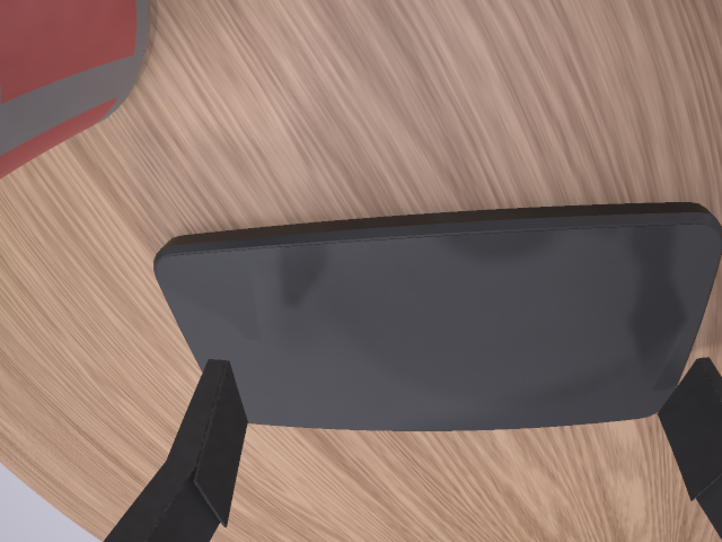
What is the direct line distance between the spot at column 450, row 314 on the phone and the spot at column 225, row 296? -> 55 mm.
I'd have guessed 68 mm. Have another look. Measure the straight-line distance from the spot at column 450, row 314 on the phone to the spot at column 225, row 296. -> 55 mm.
